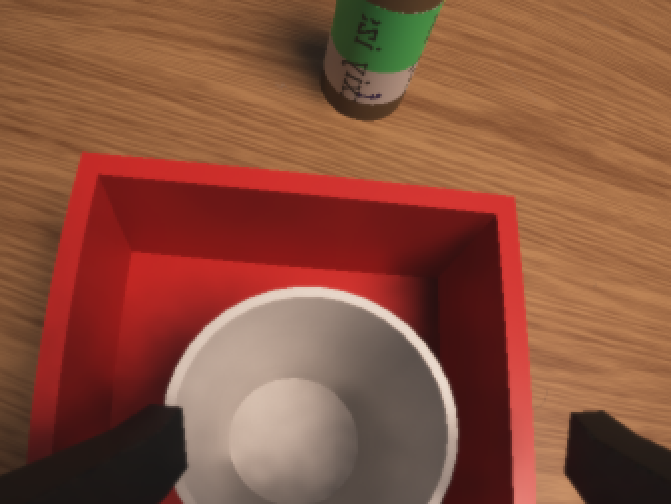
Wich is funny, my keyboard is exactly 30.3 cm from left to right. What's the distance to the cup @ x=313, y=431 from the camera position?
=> Roughly 23.2 cm
